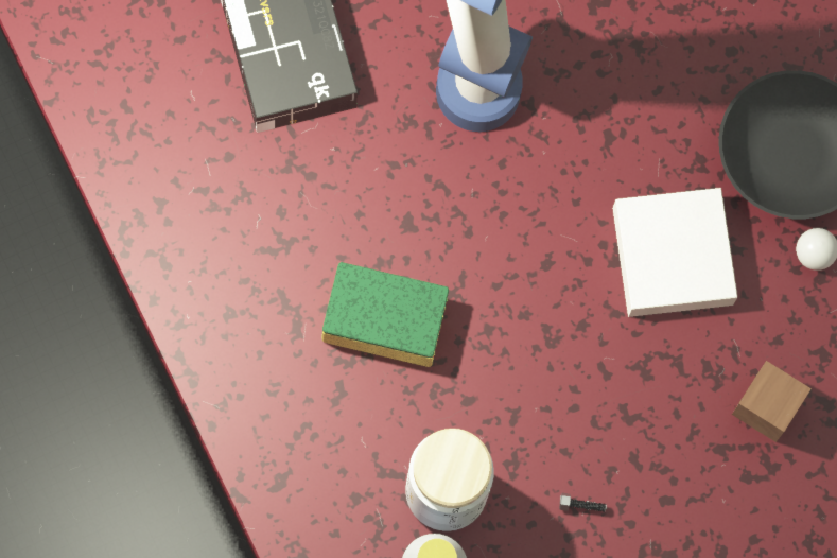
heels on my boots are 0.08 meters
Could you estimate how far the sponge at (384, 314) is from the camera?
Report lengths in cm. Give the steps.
Real size ~ 9.3 cm
Opposite edges: (328, 301), (440, 327)
Size in the image = sqrt((440 - 328)**2 + (327 - 301)**2) = 115 px
Focal length ~ 2990 px
Depth = focal length * real size / size in the image = 2990 * 9.3 / 115 = 241.8 cm
